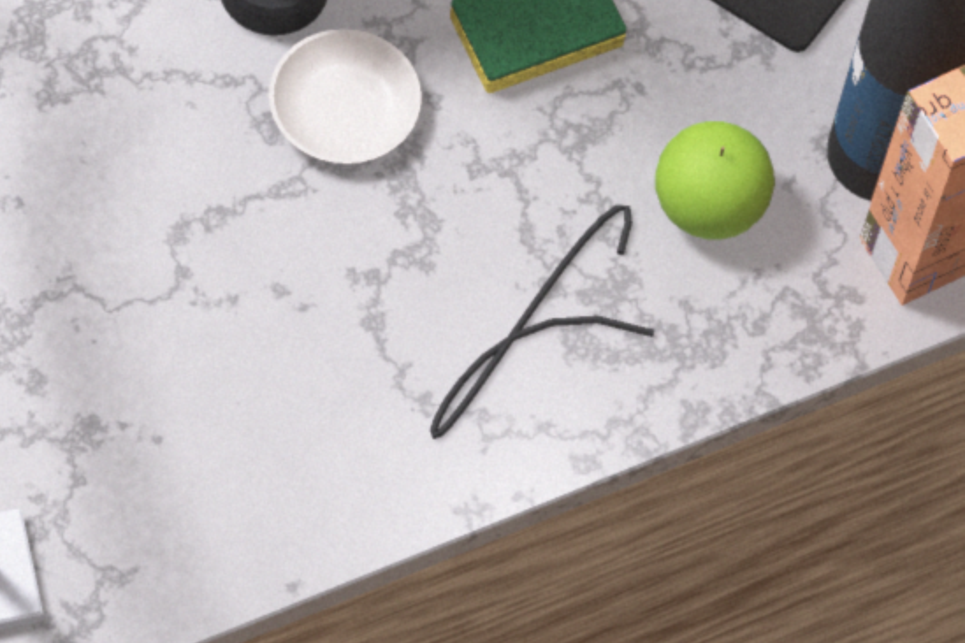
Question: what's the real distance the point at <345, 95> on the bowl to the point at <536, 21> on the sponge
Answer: About 0.14 m.

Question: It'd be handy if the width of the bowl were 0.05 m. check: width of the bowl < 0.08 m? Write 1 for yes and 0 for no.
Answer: 0

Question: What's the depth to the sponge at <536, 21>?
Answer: About 2.87 m.

